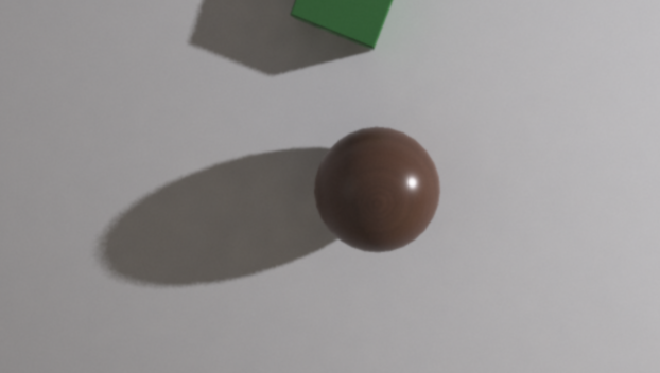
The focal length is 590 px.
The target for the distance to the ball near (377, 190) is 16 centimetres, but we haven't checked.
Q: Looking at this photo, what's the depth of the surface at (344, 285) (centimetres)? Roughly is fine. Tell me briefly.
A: 30 centimetres or so.
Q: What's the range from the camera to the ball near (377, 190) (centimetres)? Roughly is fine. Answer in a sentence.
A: It's roughly 24 centimetres from the lens.
